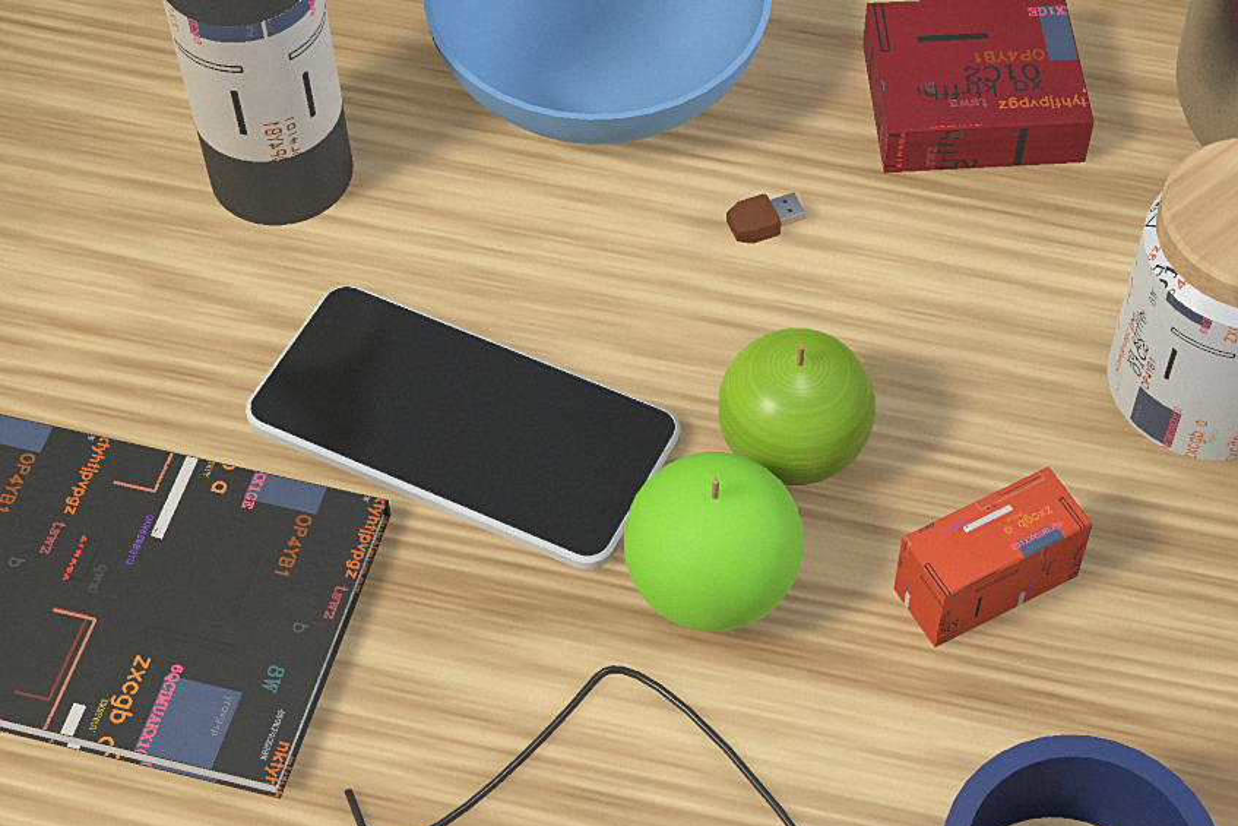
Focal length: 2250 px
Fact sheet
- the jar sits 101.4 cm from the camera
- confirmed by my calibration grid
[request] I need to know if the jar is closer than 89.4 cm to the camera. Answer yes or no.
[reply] No
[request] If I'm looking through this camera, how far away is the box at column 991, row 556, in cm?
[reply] 103.1
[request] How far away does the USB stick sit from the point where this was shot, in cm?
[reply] 118.8
